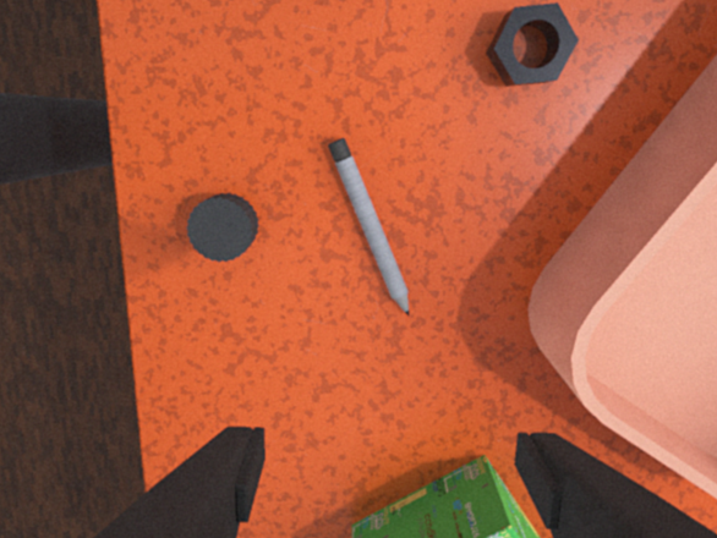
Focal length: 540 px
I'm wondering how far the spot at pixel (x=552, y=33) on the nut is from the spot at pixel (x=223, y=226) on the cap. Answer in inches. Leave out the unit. 8.3
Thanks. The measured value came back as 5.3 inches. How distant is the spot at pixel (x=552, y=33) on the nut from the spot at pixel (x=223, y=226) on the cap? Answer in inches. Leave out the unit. 5.3
